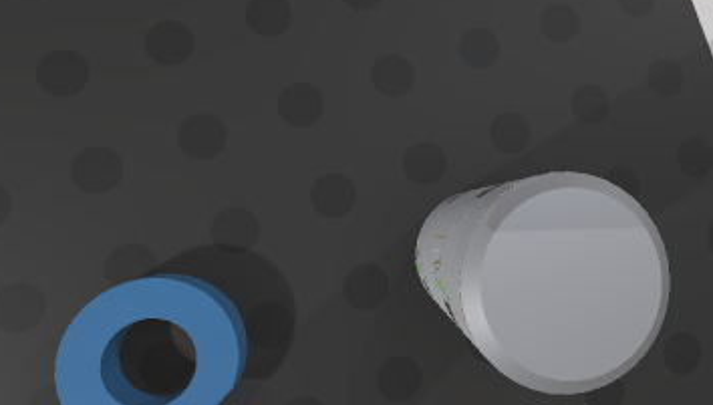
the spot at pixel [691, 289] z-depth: 28 cm
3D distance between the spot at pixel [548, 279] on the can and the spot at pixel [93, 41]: 22 cm
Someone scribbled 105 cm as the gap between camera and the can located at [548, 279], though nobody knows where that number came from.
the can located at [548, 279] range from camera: 15 cm
